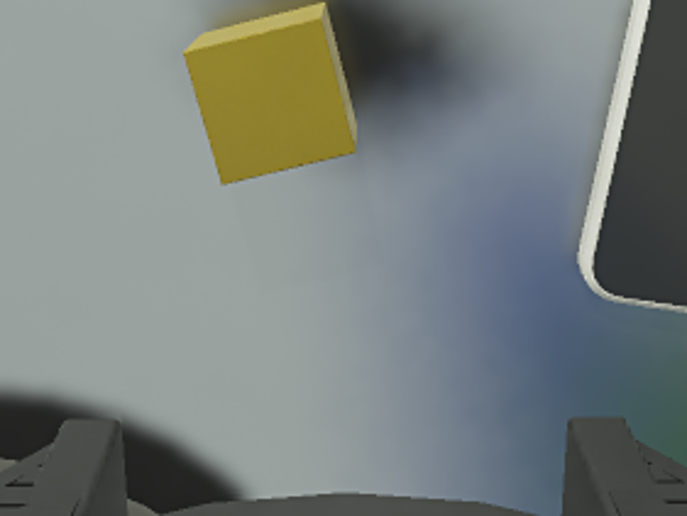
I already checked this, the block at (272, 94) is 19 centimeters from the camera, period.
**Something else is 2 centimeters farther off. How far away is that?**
21 centimeters

